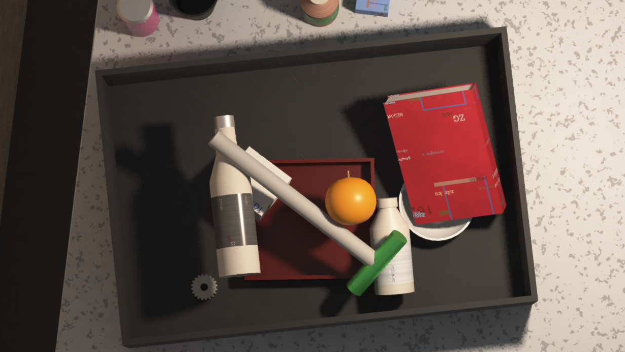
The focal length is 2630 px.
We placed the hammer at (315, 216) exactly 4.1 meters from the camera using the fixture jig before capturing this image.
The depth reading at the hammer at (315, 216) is 4.1 meters.
